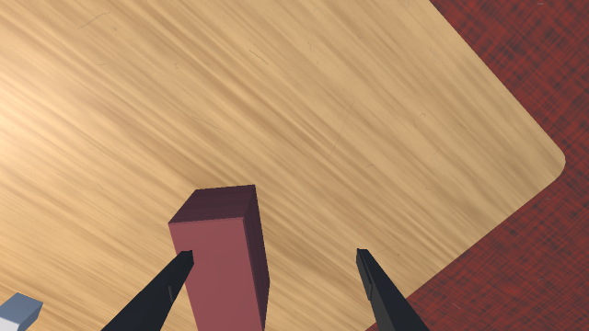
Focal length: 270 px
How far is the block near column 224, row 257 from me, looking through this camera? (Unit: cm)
The range from the camera to the block near column 224, row 257 is 13.7 cm.
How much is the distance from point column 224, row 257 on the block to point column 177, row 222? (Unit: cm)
Measured in 3D, the distance from point column 224, row 257 on the block to point column 177, row 222 is 2.9 cm.
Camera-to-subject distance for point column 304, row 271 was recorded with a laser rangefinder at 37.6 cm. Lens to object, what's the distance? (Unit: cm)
In camera coordinates, point column 304, row 271 has a depth of 37.6 cm.
